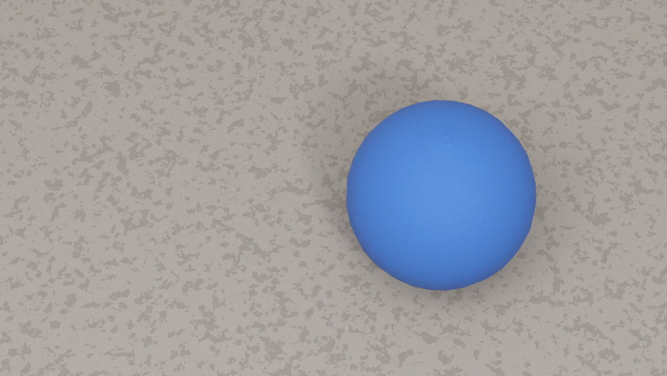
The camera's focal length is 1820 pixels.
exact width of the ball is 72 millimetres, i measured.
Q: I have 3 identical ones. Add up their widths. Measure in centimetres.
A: 21.6 cm
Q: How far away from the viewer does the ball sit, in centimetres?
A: Roughly 66.9 cm
